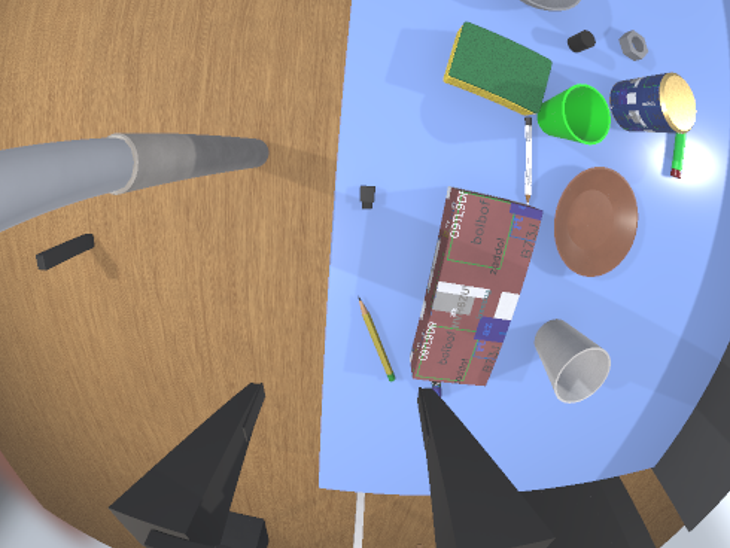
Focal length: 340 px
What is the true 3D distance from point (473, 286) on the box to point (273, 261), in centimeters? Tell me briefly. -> Around 81.2 centimetres.
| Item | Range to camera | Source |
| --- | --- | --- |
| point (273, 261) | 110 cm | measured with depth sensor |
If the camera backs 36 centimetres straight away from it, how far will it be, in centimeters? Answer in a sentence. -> That comes to 146 centimetres.
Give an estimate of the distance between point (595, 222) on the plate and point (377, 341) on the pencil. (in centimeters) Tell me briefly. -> 36.2 centimetres
